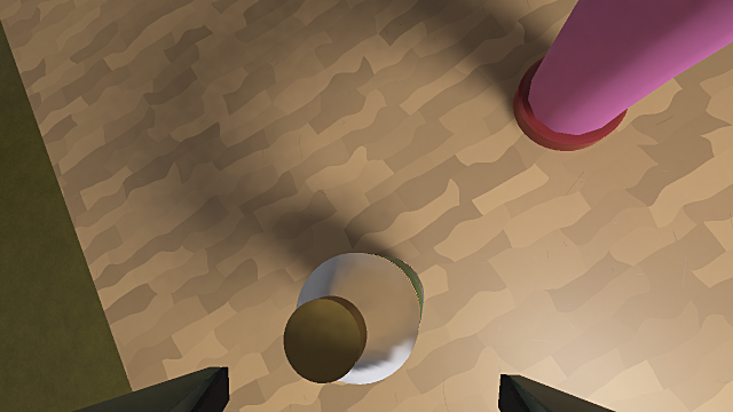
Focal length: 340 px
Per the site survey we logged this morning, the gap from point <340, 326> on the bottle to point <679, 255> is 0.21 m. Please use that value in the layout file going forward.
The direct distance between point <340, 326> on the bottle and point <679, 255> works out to 0.21 m.
